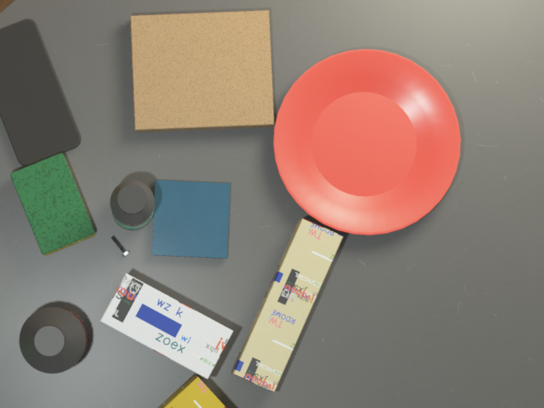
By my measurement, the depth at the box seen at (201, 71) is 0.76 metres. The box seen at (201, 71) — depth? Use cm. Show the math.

Distance ≈ 76.0 cm (as stated)
No estimate is needed, so the answer is 76.0 cm.
